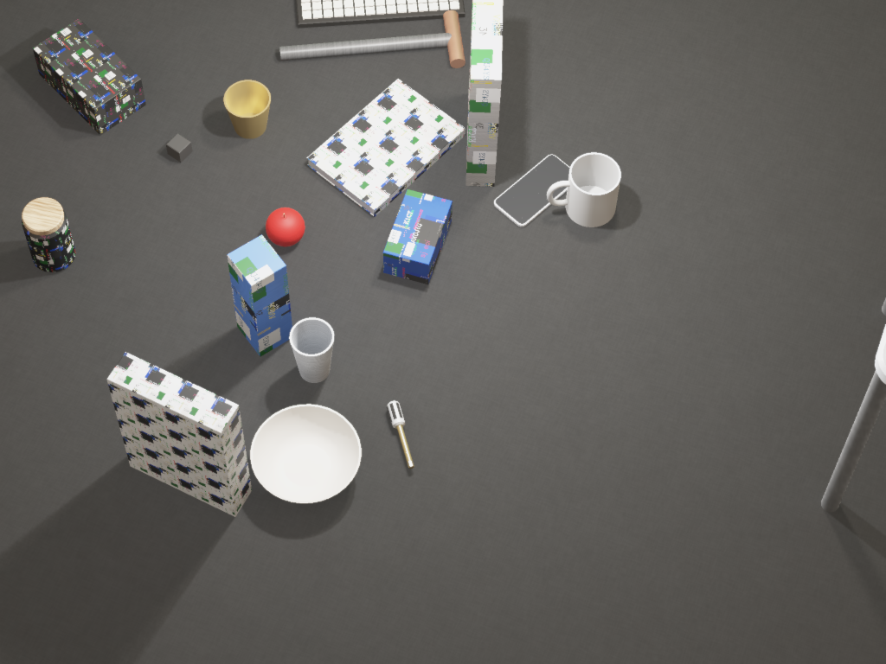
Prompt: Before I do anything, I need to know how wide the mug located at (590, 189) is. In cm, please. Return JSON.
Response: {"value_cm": 12}

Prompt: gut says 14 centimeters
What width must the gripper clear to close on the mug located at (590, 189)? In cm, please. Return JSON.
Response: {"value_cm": 12}

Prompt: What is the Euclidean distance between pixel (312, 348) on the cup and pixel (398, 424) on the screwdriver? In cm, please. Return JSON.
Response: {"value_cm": 19}

